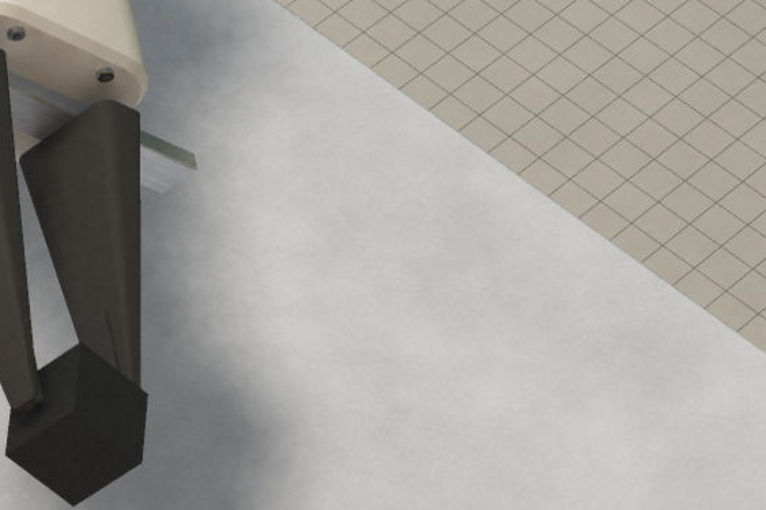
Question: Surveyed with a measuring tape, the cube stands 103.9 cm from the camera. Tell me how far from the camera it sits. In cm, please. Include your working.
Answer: Distance ≈ 103.9 cm (given)
There's nothing to calculate: the depth is 103.9 cm.
